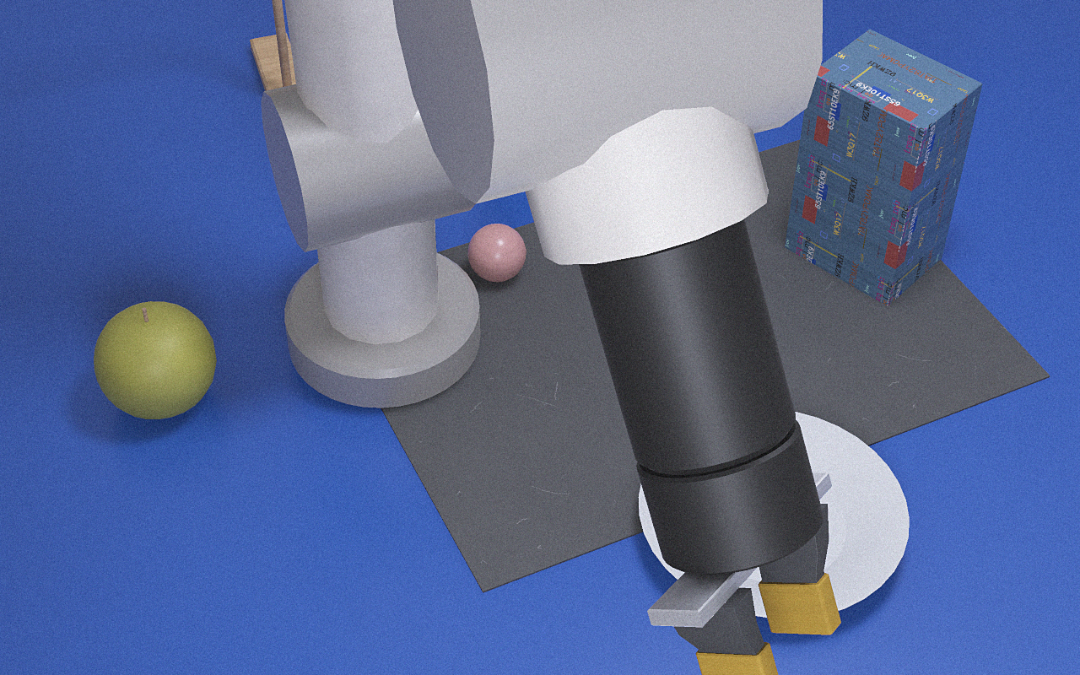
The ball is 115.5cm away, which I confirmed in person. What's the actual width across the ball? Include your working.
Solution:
Depth ~ 115.5 cm (from the question)
Endpoints: (468, 252), (525, 252)
Apparent size = 525 - 468 = 57 px
Focal length ~ 1710 px
Physical size = depth * apparent size / focal length = 115.5 * 57 / 1710 = 3.9 cm
